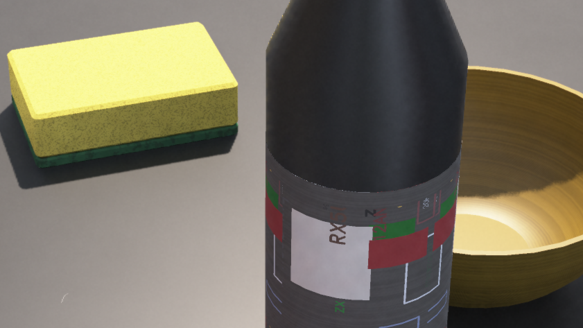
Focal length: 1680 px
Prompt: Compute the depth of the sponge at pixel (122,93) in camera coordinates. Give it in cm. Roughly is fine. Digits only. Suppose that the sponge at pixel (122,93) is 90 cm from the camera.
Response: 90

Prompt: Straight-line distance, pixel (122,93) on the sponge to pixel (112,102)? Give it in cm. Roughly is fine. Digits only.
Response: 1

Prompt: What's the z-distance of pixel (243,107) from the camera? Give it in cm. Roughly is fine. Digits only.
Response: 95

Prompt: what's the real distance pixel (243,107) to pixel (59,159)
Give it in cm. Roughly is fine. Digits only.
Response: 11

